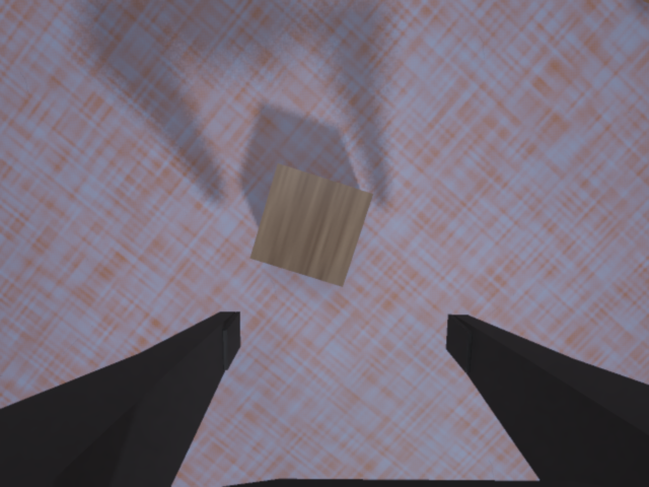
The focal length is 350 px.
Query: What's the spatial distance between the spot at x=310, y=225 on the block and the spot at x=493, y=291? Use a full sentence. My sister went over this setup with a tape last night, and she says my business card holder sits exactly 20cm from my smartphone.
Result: The vector from the spot at x=310, y=225 on the block to the spot at x=493, y=291 has a length of 12.7cm.
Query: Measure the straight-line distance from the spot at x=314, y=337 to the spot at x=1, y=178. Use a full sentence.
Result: A string stretched from the spot at x=314, y=337 to the spot at x=1, y=178 would measure 20.8cm.
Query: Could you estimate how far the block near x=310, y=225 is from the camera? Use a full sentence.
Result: The z-distance from the camera to the block near x=310, y=225 is 16.1cm.
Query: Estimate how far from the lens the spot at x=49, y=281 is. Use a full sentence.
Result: The camera sees the spot at x=49, y=281 at a depth of 21.1cm.
